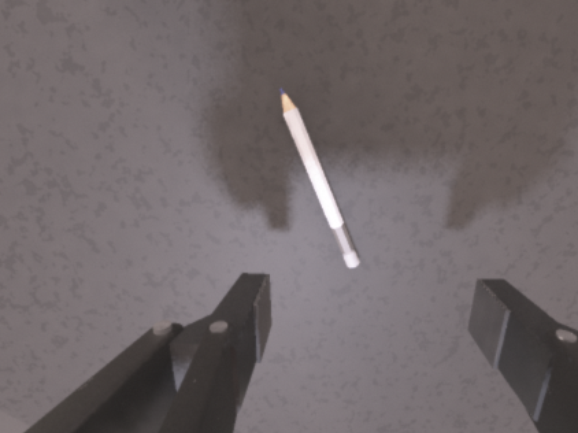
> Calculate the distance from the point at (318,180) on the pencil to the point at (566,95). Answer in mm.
129 millimeters
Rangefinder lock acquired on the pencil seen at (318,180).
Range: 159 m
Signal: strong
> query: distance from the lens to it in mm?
It looks closer to 159 millimeters, so I'd double-check that 159 m.
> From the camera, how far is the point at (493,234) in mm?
165 millimeters
